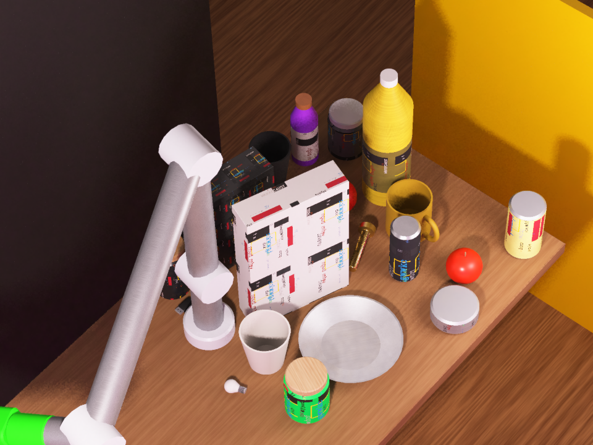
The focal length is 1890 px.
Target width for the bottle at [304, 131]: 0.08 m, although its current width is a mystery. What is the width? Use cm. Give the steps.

Depth ≈ 342.8 cm
Endpoints: (290, 129), (317, 129)
Span in the image = 317 - 290 = 27 px
True span = depth × span in the image / focal length = 342.8 × 27 / 1890 = 4.9 cm
